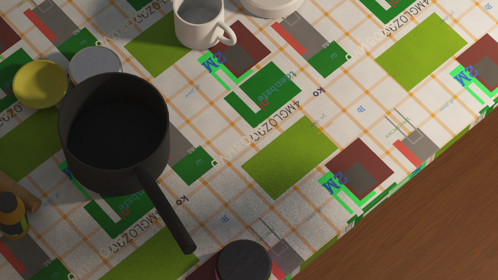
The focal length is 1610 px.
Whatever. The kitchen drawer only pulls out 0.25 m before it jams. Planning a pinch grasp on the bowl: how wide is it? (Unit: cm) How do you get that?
Distance from the camera ≈ 255.9 cm
Endpoints: (12, 84), (68, 84)
Apparent size = 68 - 12 = 56 px
Real size = distance from the camera · apparent size / focal length = 255.9 · 56 / 1610 = 8.9 cm
